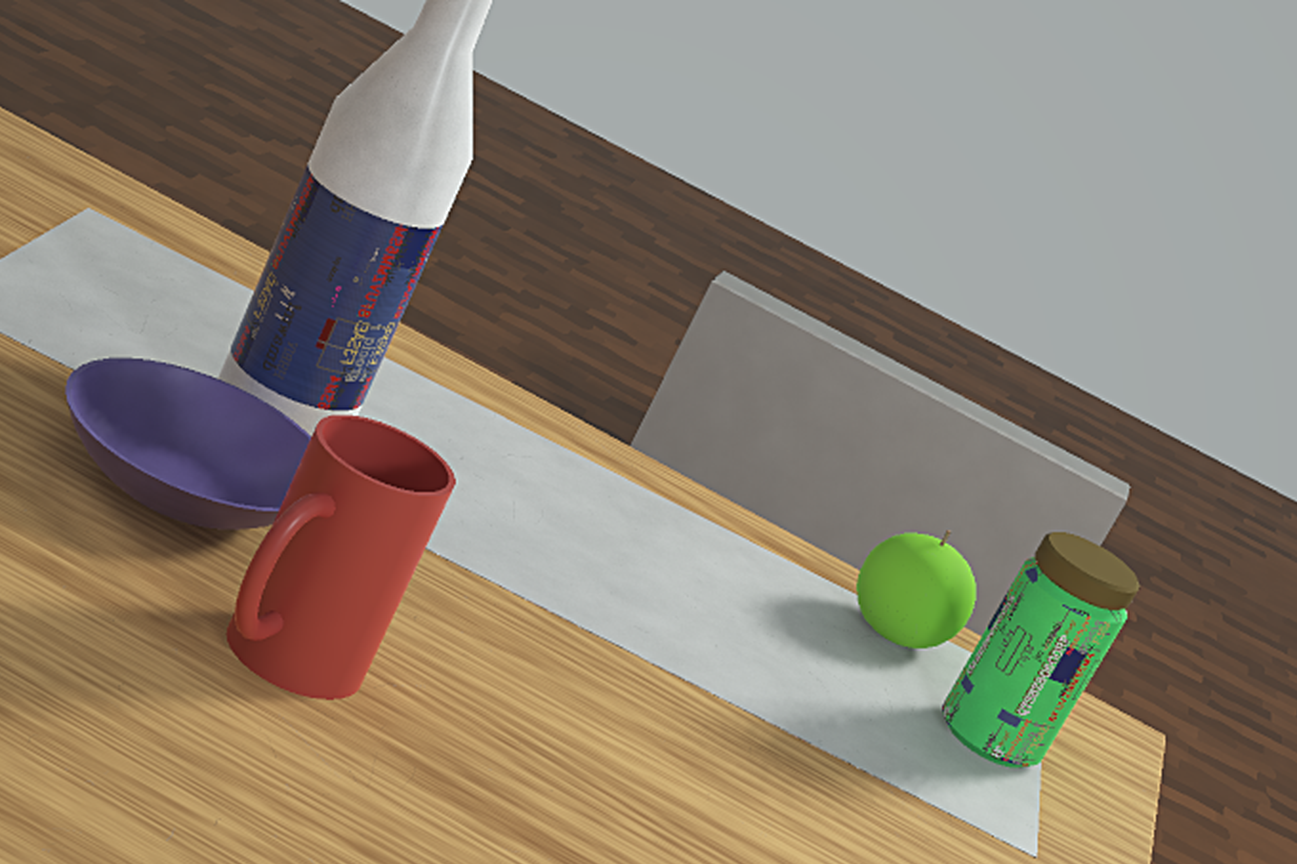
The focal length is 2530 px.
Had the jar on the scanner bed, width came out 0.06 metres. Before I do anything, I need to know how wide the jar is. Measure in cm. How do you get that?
True span = 6.0 cm (your figure)
No estimate is needed, so the answer is 6.0 cm.
